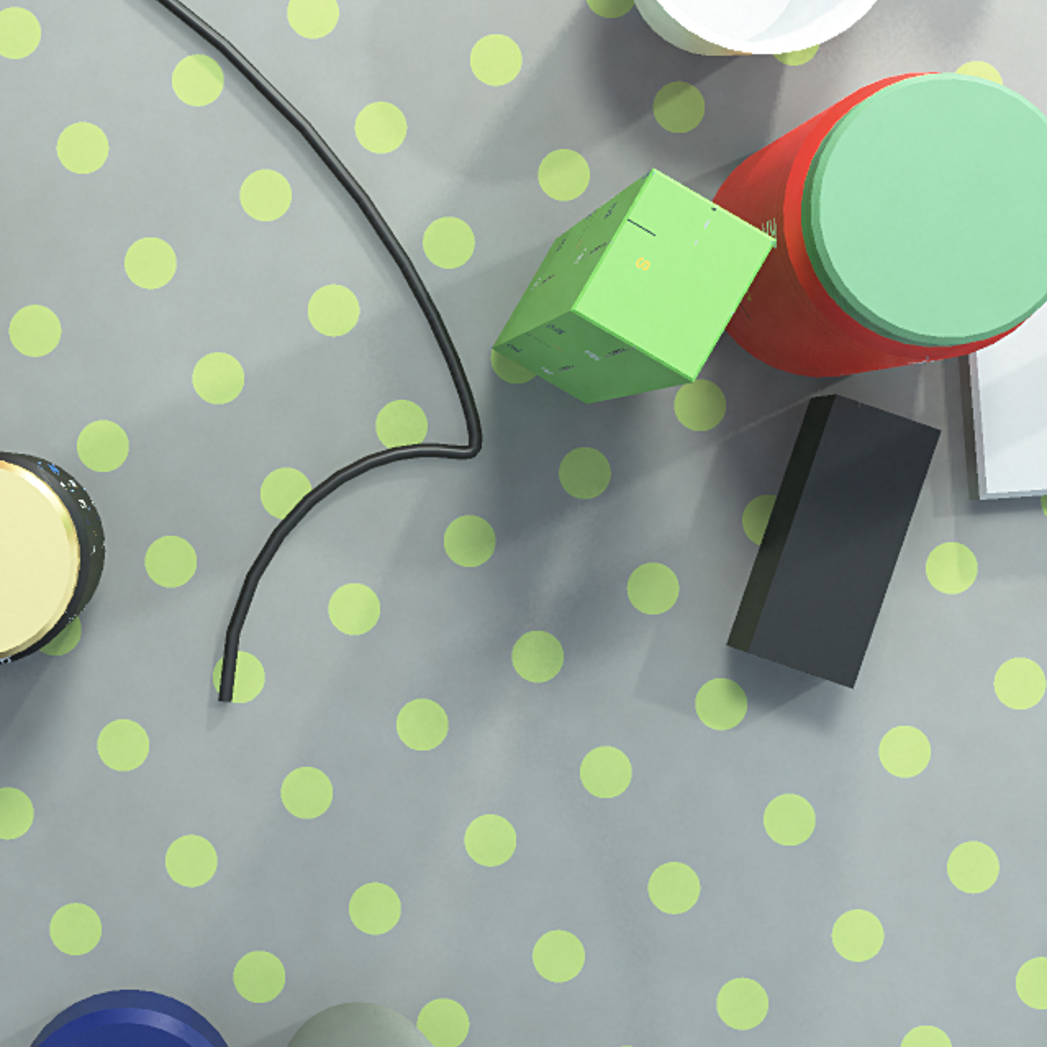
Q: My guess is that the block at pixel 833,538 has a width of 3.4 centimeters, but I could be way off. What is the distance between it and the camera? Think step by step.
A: Real size ≈ 4.4 cm
Endpoints: (770, 516), (897, 559)
Size in the image = sqrt((897 - 770)^2 + (559 - 516)^2) = 134 px
Focal length ≈ 2350 px
Depth = focal length * real size / size in the image = 2350 * 4.4 / 134 = 77.2 cm
